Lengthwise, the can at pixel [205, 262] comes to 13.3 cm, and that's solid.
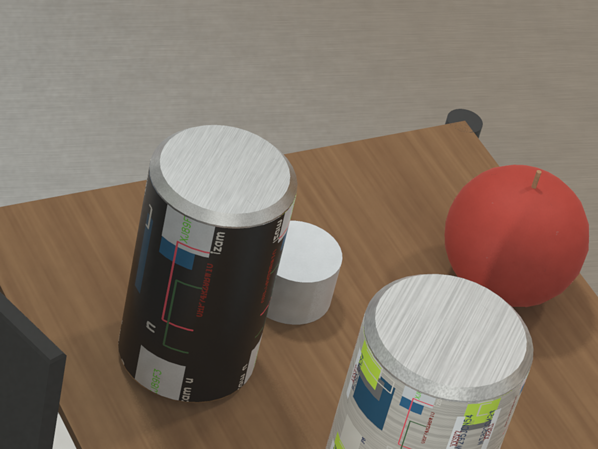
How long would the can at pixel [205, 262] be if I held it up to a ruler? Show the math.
Actual size ≈ 13.3 cm (as stated)
No estimate is needed, so the answer is 13.3 cm.
